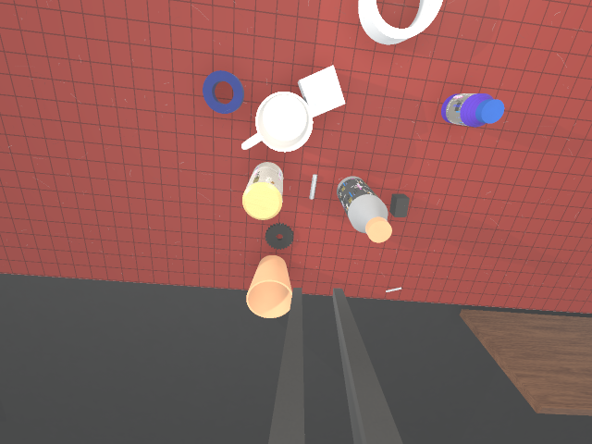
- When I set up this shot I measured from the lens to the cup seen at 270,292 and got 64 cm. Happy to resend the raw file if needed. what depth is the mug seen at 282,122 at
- ~54.3 cm
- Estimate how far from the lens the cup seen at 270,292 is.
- 64 cm
